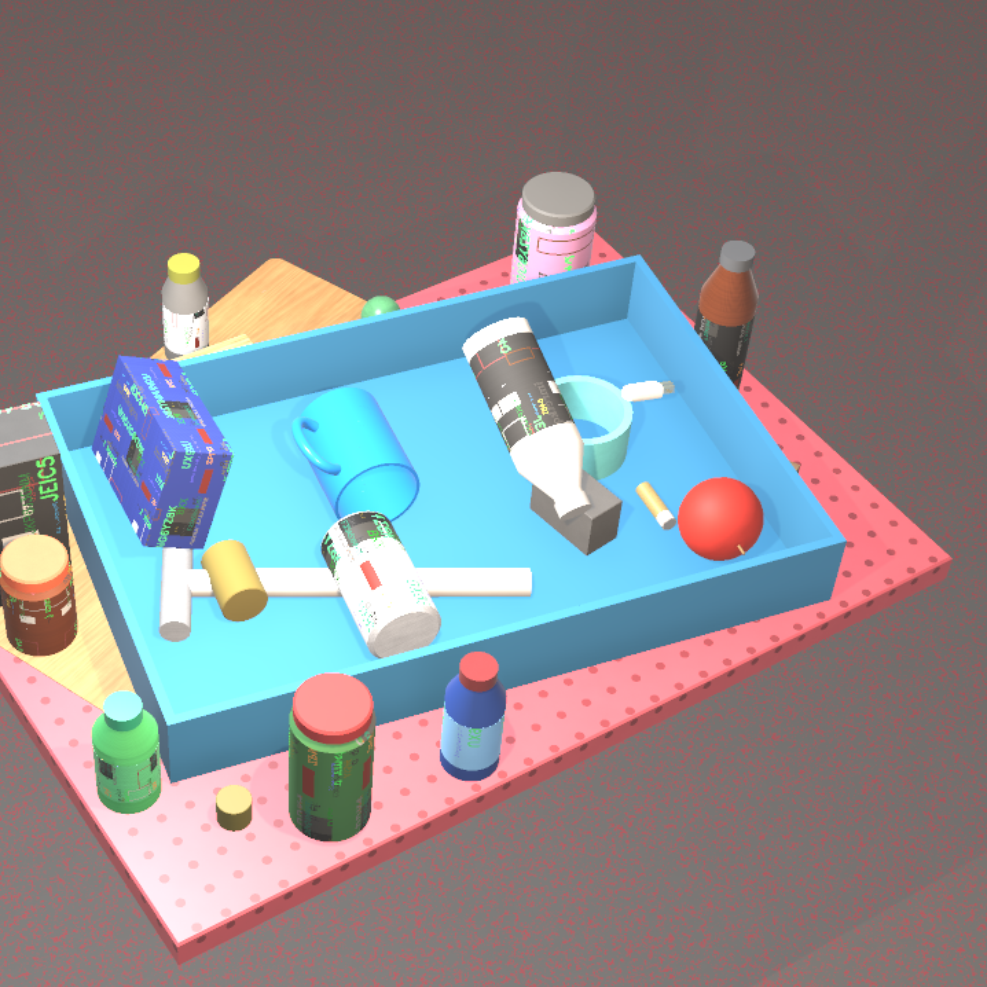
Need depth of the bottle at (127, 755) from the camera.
The z-distance from the camera to the bottle at (127, 755) is 168 cm.
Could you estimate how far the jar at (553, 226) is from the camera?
In camera coordinates, the jar at (553, 226) has a depth of 204 cm.
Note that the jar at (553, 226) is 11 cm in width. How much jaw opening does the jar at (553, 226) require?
The span of the jar at (553, 226) from edge to edge is 11 cm.
